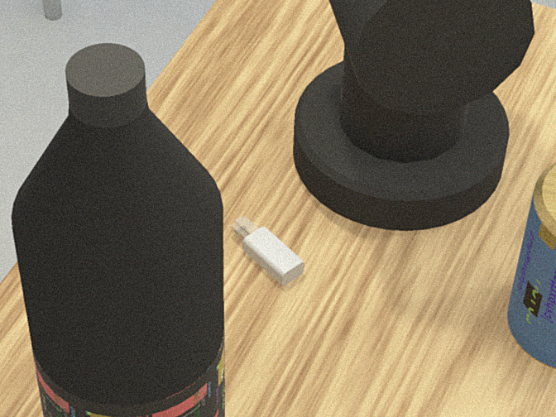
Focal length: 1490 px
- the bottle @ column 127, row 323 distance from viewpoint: 24 inches
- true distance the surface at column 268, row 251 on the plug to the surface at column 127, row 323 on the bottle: 12 inches
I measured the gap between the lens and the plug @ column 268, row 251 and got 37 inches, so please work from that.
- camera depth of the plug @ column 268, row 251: 37 inches
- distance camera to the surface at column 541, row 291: 34 inches
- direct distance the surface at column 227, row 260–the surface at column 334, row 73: 6 inches
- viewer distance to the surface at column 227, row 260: 37 inches
